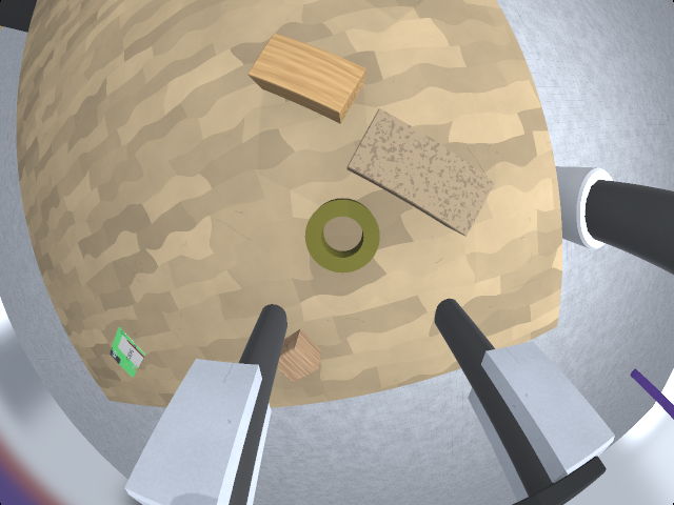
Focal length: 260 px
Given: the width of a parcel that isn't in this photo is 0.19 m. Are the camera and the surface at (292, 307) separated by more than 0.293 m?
No.
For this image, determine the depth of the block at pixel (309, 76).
0.148 m.
